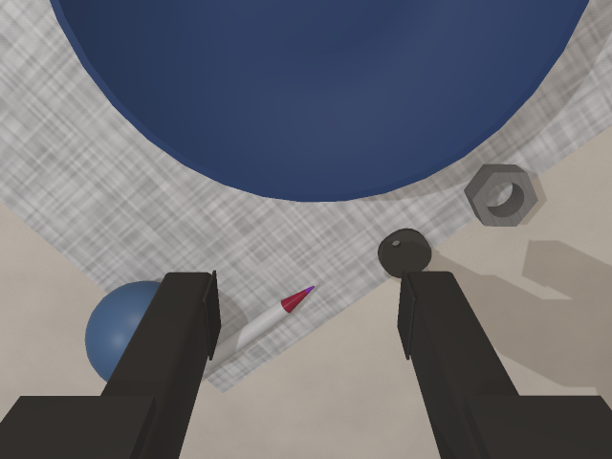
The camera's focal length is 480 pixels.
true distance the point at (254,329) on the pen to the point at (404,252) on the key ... 8.6 cm.
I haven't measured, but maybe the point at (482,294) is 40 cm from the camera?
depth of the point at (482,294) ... 25.2 cm.
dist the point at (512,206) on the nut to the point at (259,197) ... 11.8 cm.
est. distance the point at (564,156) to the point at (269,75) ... 13.9 cm.
